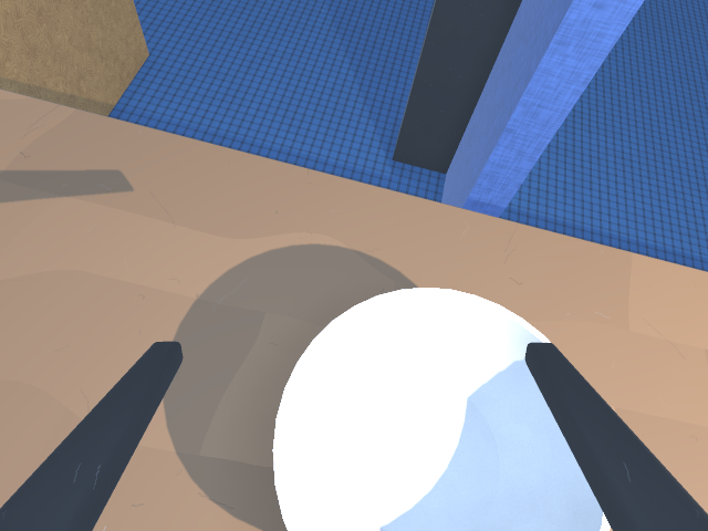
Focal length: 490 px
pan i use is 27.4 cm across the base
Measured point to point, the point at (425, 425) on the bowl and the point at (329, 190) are 13.4 cm apart.
